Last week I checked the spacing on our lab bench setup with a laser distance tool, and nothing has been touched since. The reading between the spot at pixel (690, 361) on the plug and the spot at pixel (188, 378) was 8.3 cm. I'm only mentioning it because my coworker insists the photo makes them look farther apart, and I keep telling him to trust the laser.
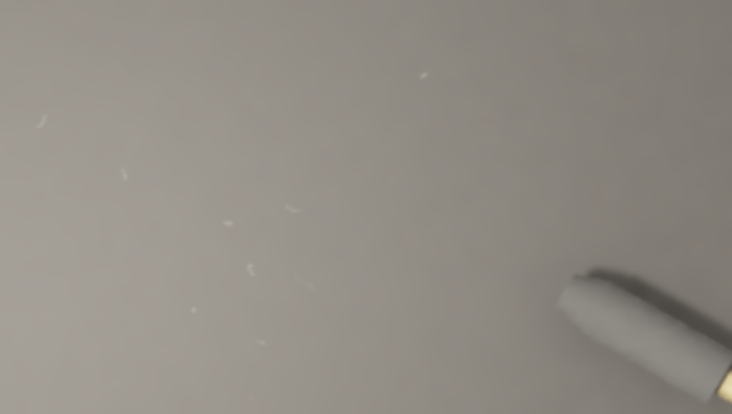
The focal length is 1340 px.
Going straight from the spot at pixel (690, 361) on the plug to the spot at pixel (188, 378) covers 8.3 cm.
